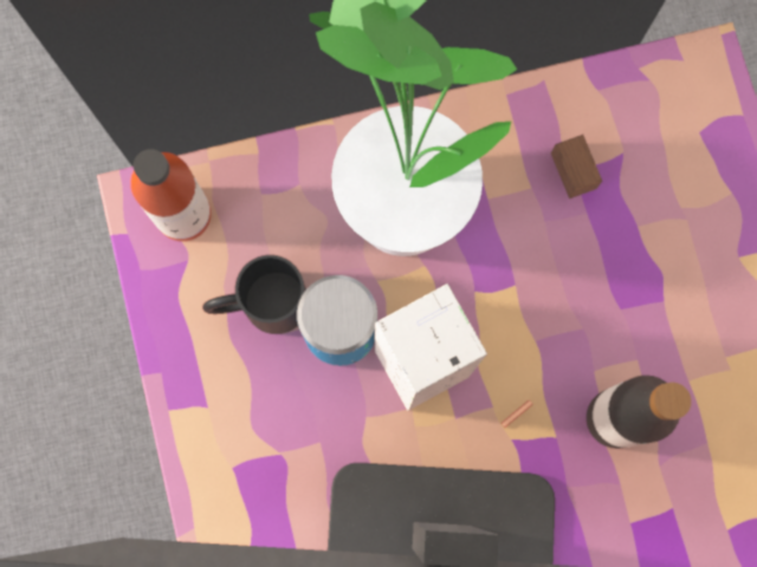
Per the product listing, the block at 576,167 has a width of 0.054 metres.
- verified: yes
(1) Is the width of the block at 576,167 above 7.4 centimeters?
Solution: no
